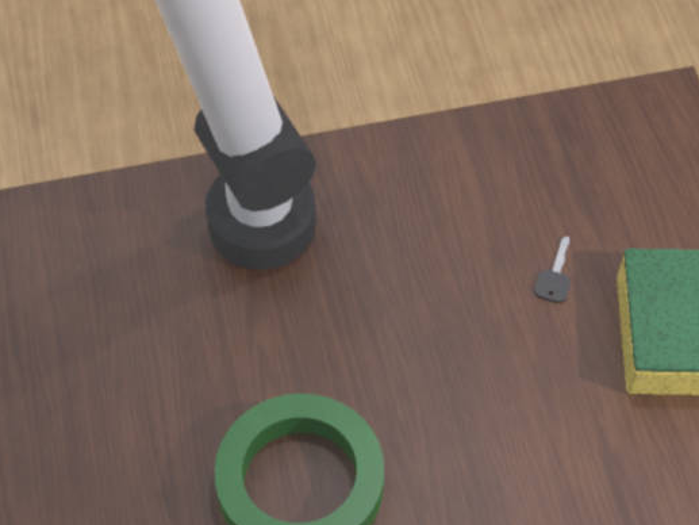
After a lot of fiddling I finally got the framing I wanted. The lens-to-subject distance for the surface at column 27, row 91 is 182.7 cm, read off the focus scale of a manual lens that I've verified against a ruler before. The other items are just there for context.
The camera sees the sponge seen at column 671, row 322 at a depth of 89.7 cm.
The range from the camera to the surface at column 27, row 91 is 182.7 cm.
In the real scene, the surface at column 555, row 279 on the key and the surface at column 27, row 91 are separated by 104.8 cm, point to point.
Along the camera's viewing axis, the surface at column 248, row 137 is 85.8 cm out.
